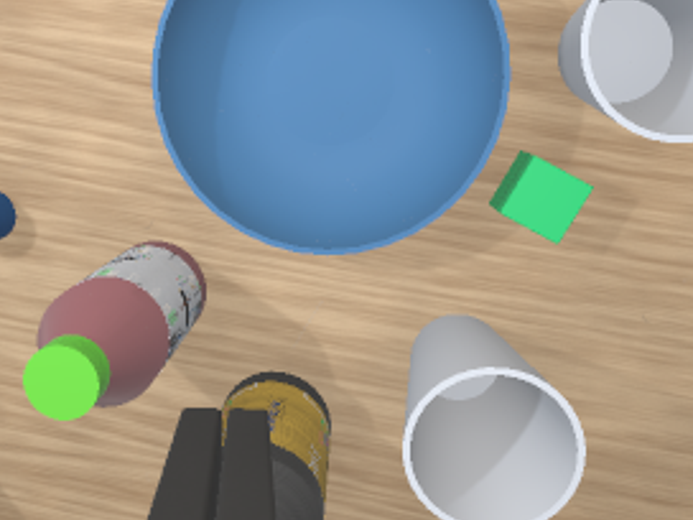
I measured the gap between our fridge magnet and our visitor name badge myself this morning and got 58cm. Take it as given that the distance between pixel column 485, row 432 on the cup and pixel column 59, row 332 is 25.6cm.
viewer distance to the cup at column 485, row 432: 45.6cm
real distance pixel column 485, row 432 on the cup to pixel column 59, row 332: 25.6cm
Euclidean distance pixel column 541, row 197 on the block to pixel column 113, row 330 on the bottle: 25cm
